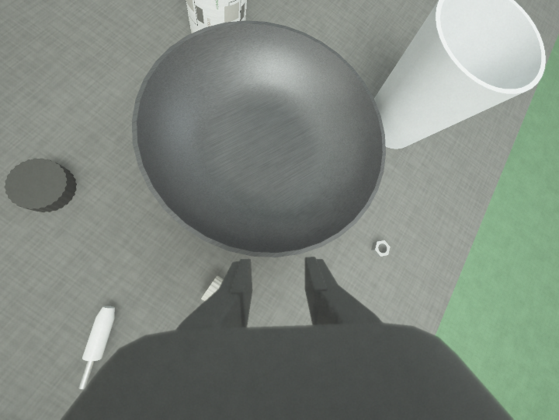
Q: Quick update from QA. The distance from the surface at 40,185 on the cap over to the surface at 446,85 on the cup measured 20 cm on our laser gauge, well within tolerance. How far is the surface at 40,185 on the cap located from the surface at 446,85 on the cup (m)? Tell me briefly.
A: Straight line: 0.2 metres.
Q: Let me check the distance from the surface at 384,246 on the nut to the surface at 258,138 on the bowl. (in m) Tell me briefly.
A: 0.105 metres
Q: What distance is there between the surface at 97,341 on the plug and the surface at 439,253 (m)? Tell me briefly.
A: Straight line: 0.203 metres.
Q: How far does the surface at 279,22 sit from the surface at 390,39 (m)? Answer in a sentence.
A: It comes to 0.09 metres.
